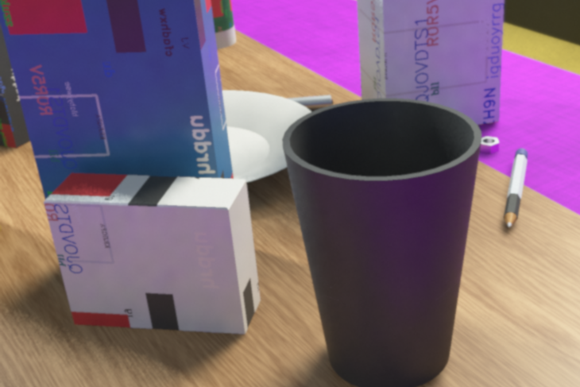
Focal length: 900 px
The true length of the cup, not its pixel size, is 5in.
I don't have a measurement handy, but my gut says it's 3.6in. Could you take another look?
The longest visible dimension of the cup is 5in.
